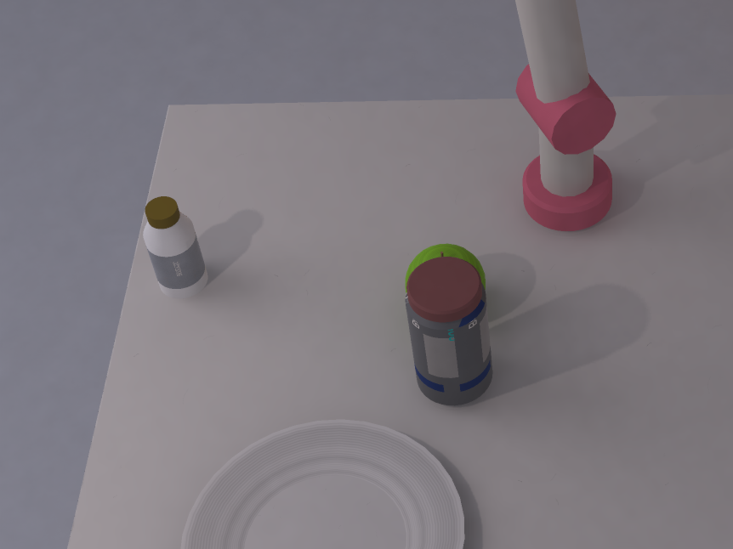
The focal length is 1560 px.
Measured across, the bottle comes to 0.05 m.
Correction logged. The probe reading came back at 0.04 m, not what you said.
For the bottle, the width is 0.04 m.
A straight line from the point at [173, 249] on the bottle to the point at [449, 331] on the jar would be 0.26 m long.
